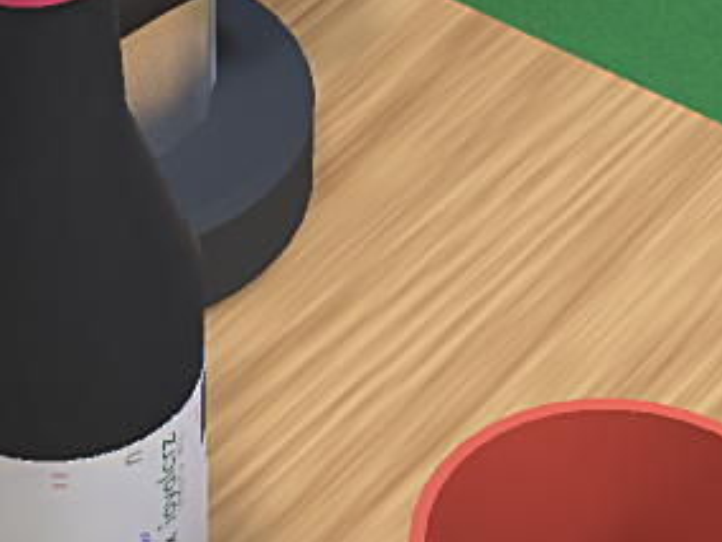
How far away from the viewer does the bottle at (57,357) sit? about 53 centimeters
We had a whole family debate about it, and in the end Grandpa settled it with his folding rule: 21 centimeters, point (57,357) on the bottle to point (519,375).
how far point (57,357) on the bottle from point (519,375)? 21 centimeters
